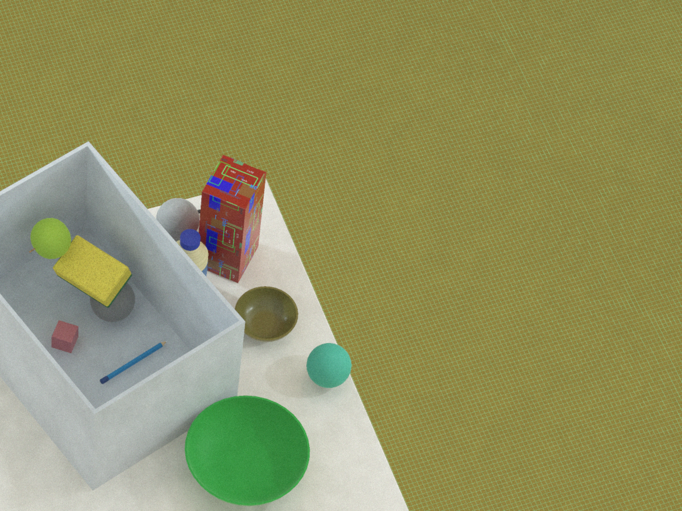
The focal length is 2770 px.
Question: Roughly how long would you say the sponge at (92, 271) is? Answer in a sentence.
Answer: The longest visible dimension of the sponge at (92, 271) is 0.1 metres.

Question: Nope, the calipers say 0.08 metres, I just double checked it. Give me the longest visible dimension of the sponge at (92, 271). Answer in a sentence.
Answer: The span of the sponge at (92, 271) along its longest direction is 0.08 metres.

